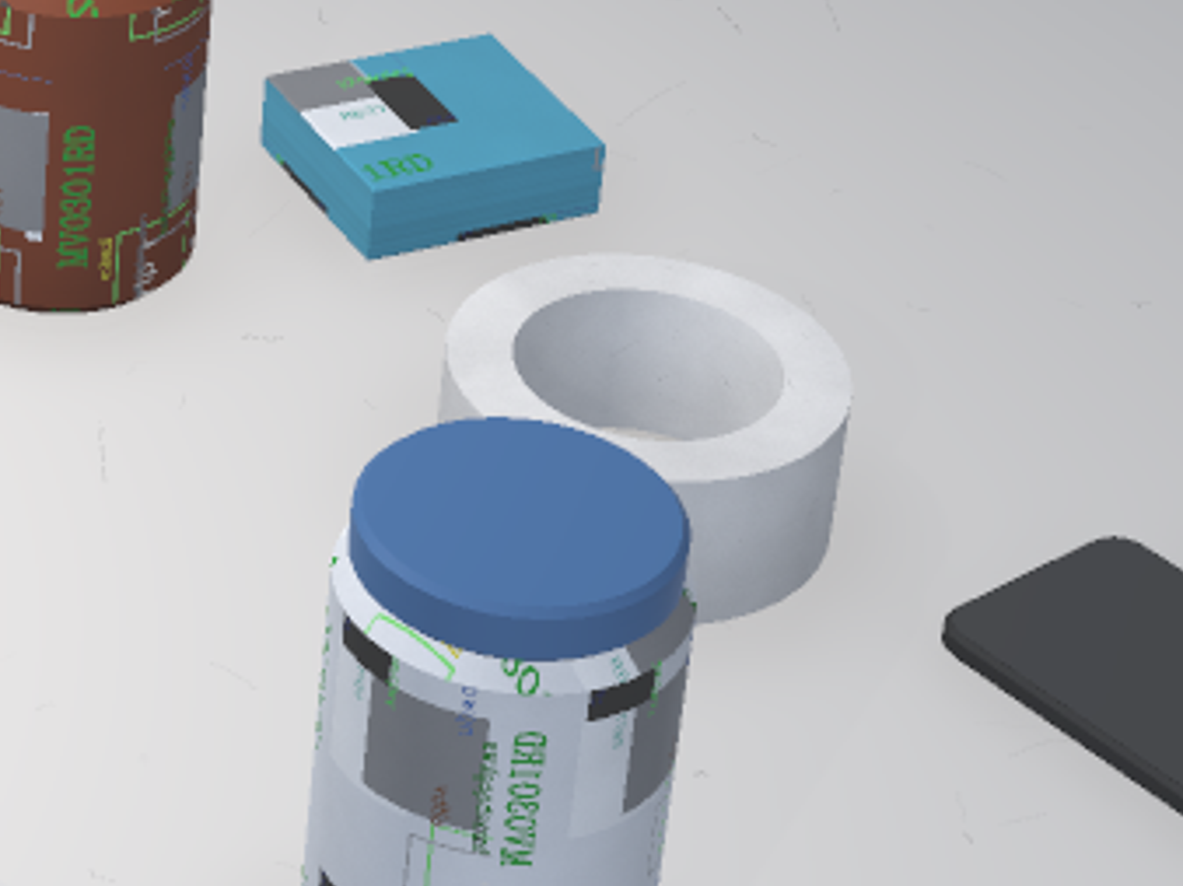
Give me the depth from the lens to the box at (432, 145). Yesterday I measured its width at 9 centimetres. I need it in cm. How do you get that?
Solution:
Actual size = 9.0 cm (given)
Edge pixels: (288, 174), (577, 119)
Size in the image = sqrt((577 - 288)^2 + (174 - 119)^2) = 294 px
Focal length ≈ 4500 px
Depth = focal length * actual size / size in the image = 4500 * 9.0 / 294 = 137.8 cm
